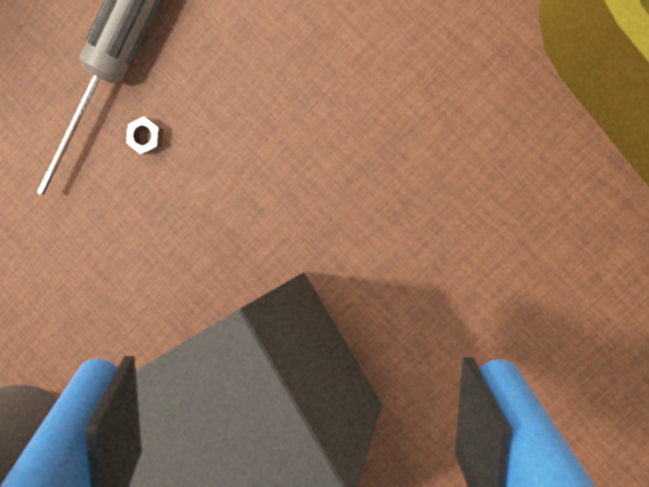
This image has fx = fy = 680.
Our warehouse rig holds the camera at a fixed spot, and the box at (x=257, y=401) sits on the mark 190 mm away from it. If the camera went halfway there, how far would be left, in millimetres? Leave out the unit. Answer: 95
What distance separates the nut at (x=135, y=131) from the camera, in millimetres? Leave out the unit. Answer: 283
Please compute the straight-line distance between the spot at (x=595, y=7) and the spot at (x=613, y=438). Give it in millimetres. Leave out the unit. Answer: 162
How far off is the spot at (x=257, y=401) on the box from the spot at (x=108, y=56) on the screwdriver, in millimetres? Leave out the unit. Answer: 157
